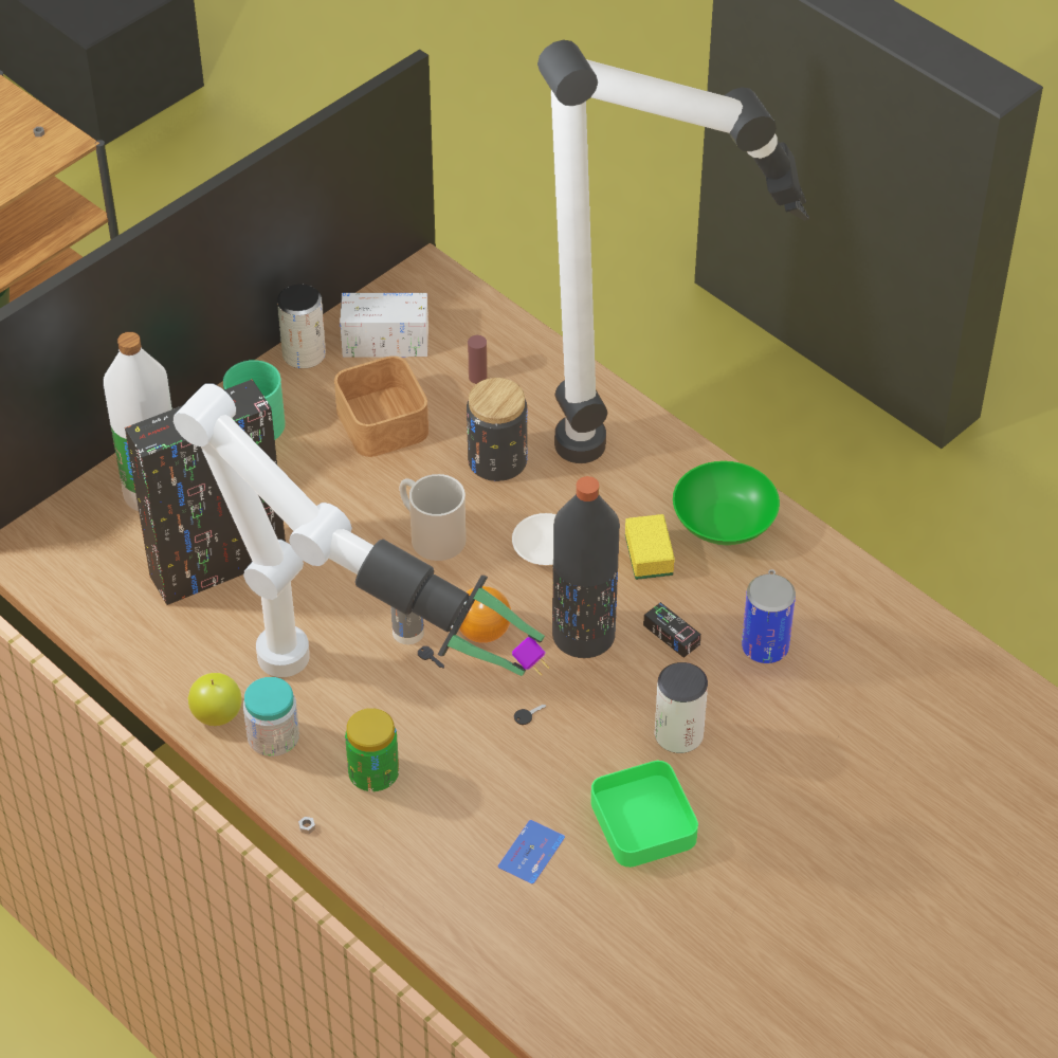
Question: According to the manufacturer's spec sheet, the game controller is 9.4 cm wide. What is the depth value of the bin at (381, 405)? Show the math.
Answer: Actual size ~ 13.1 cm
Edge pixels: (340, 418), (424, 393)
Size in the image = sqrt((424 - 340)**2 + (418 - 393)**2) = 88 px
Focal length ~ 2640 px
Distance from the camera = focal length * actual size / size in the image = 2640 * 13.1 / 88 = 393.0 cm
